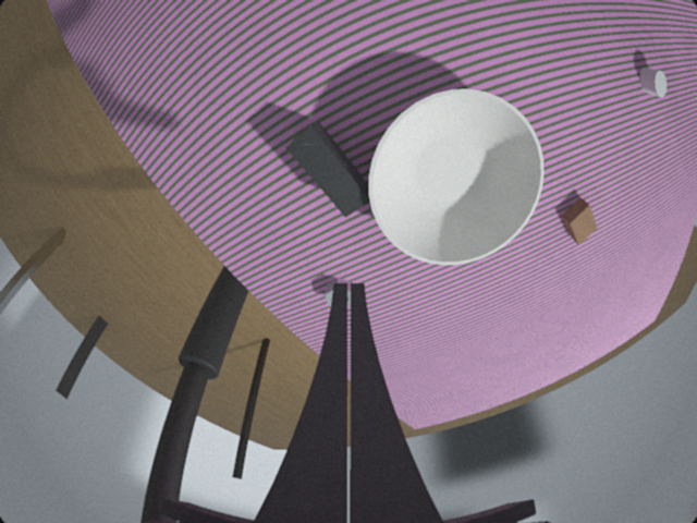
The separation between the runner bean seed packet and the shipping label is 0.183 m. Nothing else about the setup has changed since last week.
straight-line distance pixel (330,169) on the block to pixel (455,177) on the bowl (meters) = 0.12
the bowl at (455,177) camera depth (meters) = 0.23
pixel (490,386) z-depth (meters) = 0.517
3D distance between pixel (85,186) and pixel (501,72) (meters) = 2.172
